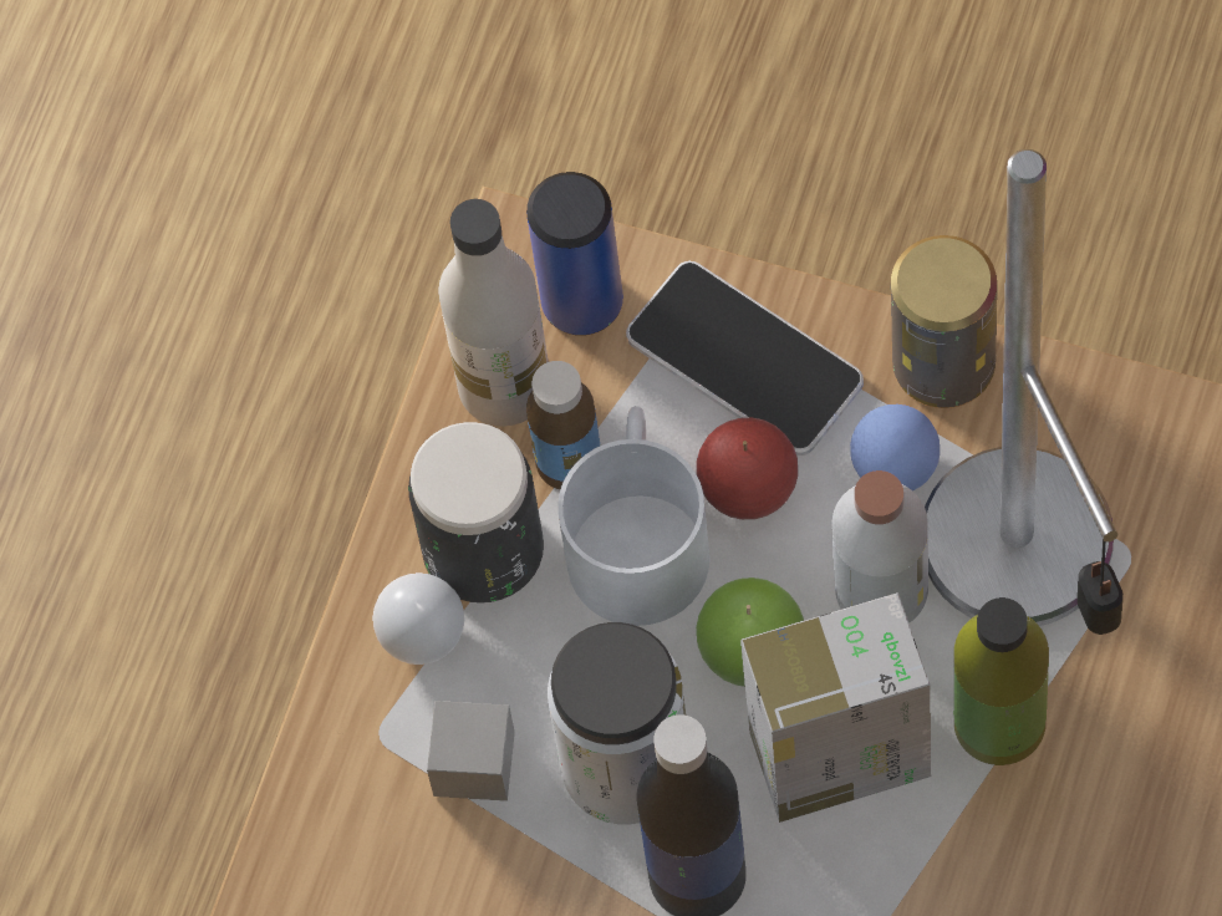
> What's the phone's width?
~0.07 metres
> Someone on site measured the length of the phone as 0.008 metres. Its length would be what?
About 0.15 metres, going by the photo. Is 0.008 metres a typo?
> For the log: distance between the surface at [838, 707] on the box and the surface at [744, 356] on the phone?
~0.34 metres
